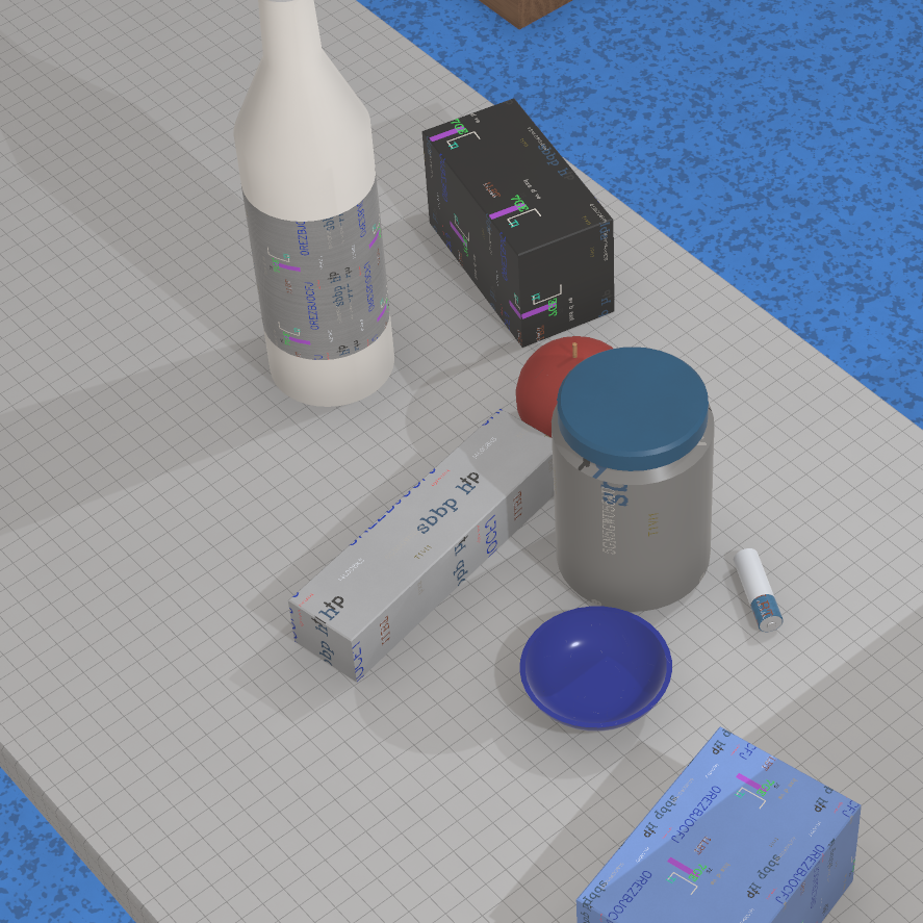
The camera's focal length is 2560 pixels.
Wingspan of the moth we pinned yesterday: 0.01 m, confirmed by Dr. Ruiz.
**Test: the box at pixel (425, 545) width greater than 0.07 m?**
nope

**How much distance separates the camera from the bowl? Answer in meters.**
1.39

